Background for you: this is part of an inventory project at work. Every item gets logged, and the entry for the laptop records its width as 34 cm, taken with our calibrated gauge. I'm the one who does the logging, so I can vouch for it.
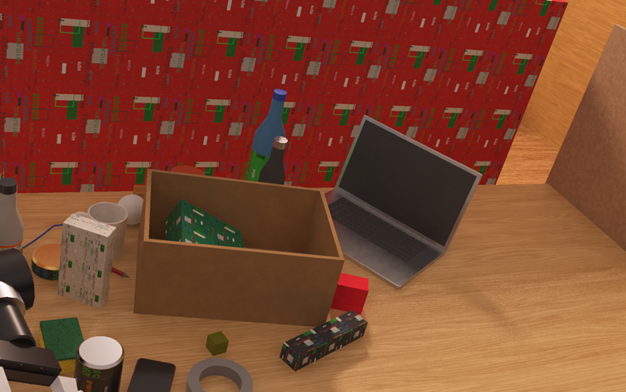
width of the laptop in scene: 34 cm
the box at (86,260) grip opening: 9 cm
